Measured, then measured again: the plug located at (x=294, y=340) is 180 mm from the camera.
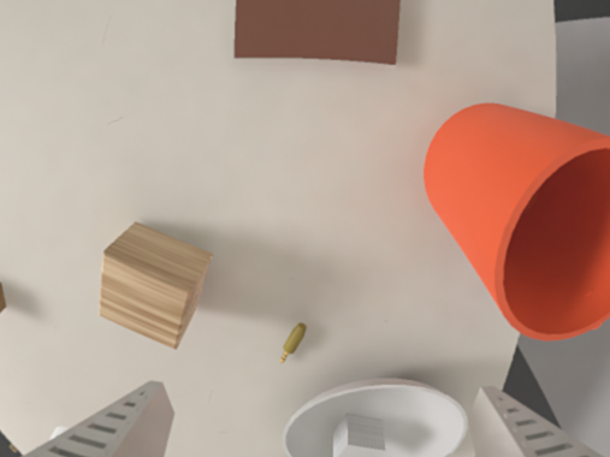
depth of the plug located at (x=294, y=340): 180 mm.
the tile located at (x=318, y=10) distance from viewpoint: 119 mm.
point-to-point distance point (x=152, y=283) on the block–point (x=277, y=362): 92 mm.
